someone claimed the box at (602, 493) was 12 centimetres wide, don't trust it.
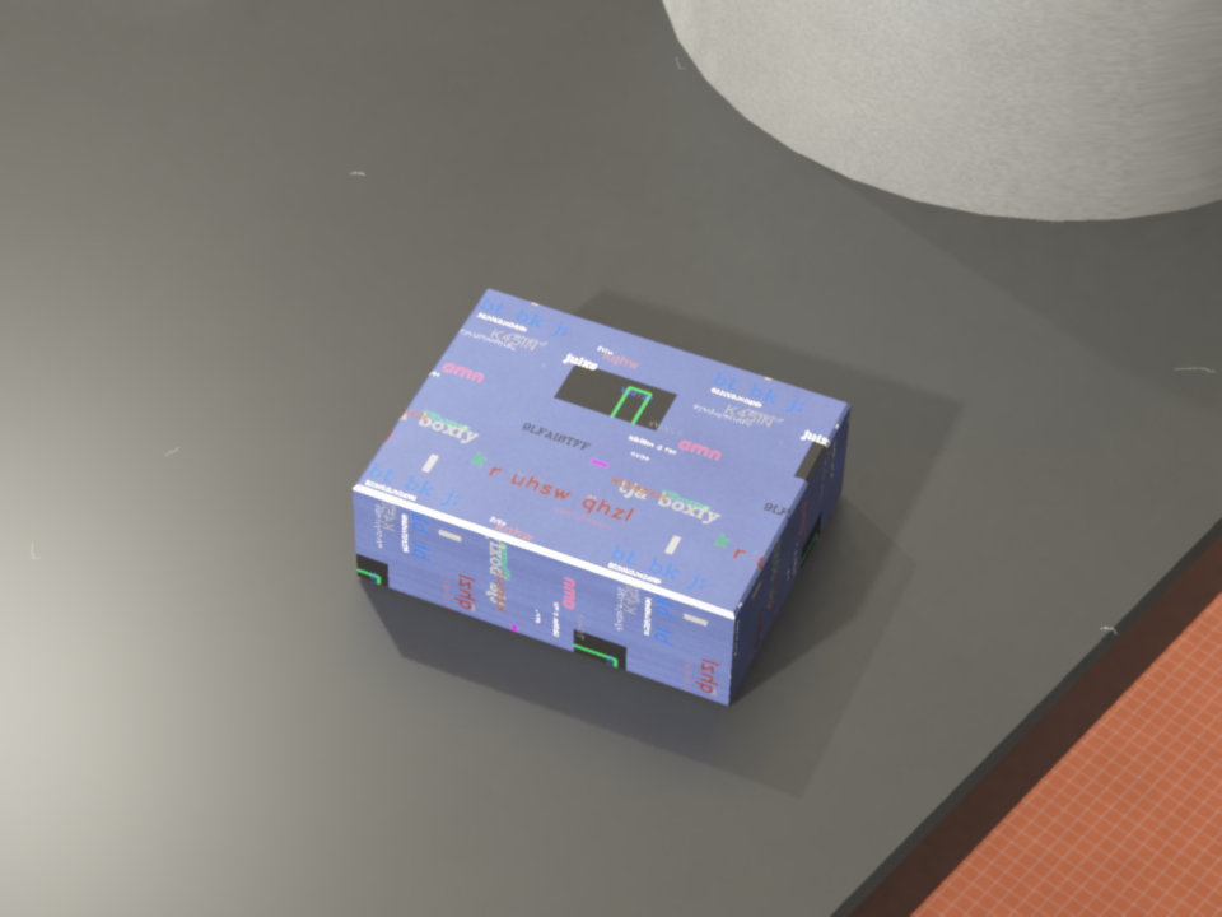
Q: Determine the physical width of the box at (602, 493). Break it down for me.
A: Depth ~ 69.6 cm
Endpoints: (400, 419), (805, 560)
Apparent size = sqrt((805 - 400)**2 + (560 - 419)**2) = 429 px
Focal length ~ 3250 px
Physical size = depth * apparent size / focal length = 69.6 * 429 / 3250 = 9.2 cm
